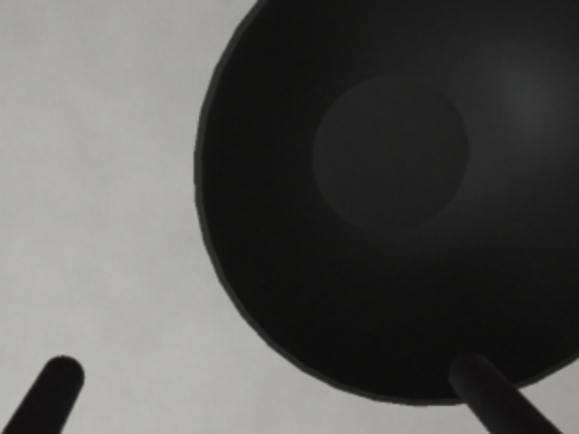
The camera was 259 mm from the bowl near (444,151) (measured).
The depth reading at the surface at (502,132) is 257 mm.
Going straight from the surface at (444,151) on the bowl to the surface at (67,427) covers 203 mm.
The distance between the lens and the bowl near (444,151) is 259 mm.
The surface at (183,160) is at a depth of 248 mm.
